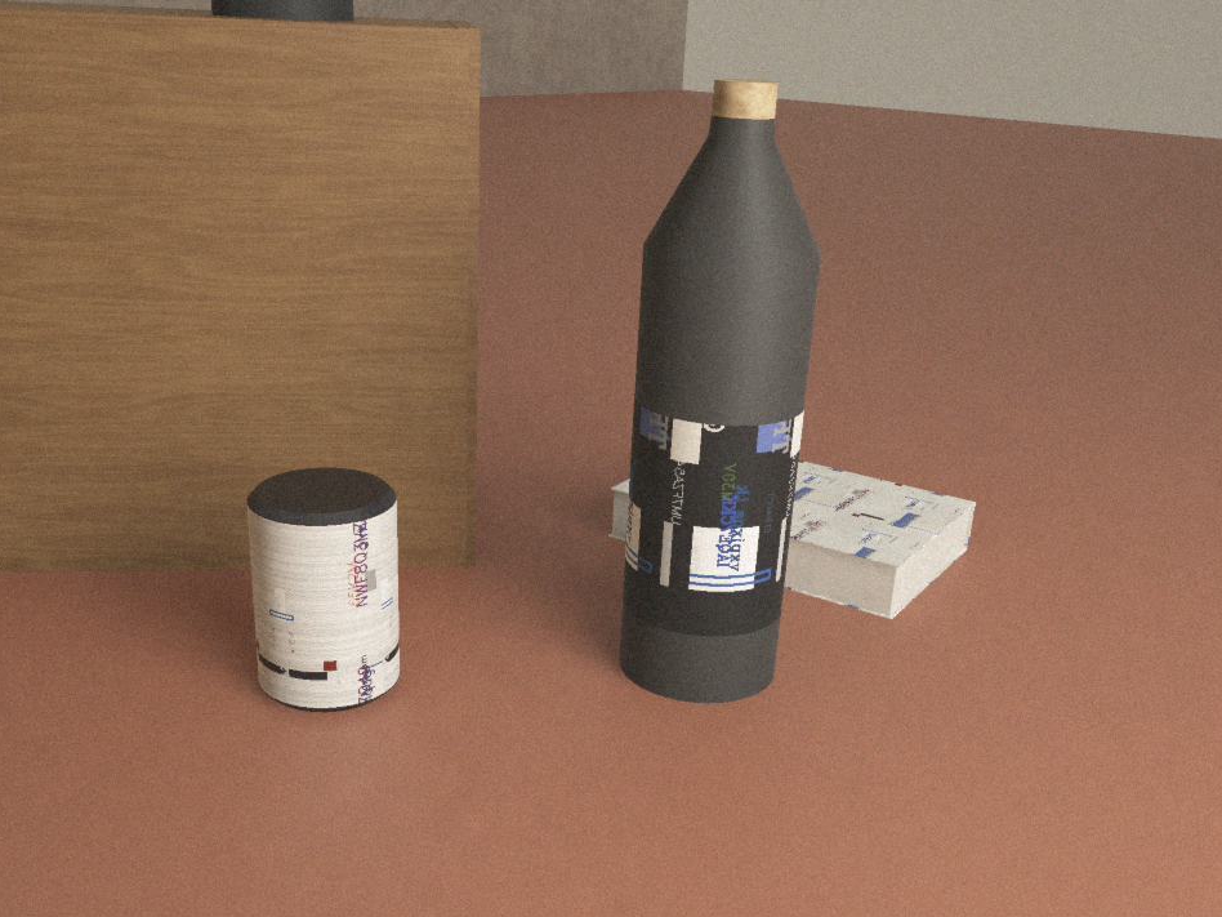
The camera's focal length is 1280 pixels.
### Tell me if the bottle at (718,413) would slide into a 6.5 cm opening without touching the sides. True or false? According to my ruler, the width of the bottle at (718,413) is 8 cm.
False

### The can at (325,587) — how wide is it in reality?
6.8 cm

